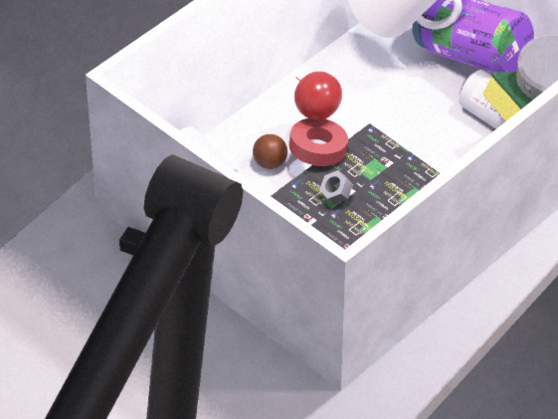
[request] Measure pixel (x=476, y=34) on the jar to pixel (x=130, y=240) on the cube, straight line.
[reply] 0.5 m
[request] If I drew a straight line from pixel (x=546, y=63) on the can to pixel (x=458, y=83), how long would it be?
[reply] 0.21 m
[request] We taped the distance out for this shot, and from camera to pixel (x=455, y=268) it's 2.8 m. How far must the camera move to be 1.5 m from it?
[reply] 1.3 m
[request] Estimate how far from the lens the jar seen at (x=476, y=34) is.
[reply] 2.99 m
